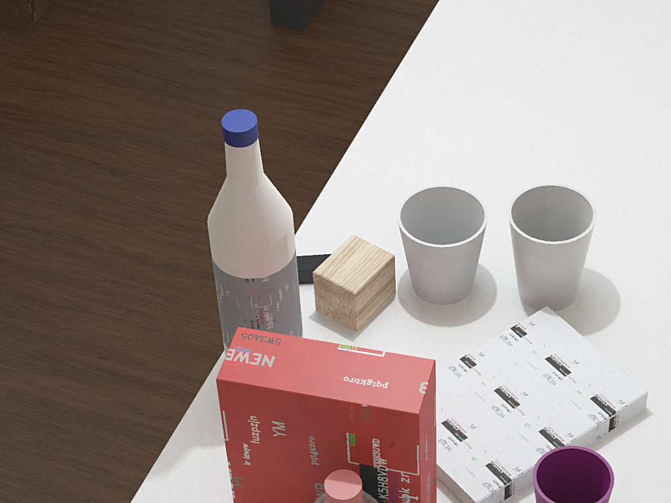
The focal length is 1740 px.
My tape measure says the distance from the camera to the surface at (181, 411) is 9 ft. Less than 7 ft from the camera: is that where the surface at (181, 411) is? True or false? false
